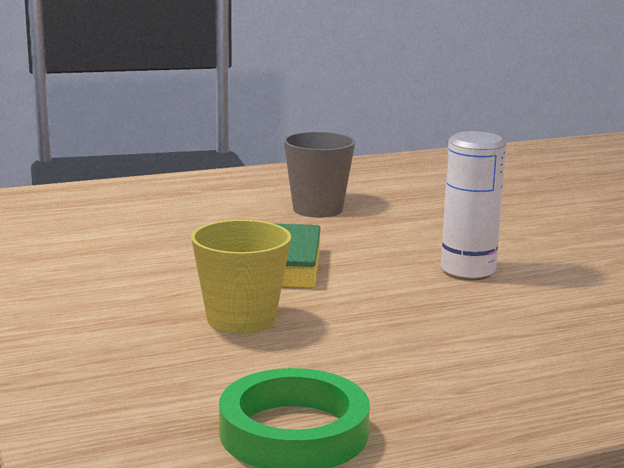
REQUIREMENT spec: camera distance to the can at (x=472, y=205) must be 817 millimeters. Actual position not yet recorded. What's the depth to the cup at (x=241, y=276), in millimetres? Estimated at 898mm.
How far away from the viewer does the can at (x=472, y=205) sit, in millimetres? 1019mm, roughly.
